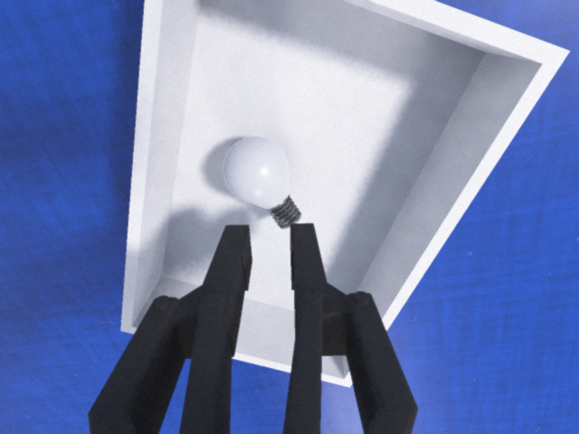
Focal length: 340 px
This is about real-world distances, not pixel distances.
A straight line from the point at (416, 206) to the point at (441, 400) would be 19.3 cm long.
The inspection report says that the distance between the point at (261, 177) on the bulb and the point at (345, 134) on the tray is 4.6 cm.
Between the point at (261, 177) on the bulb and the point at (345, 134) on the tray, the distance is 4.6 cm.
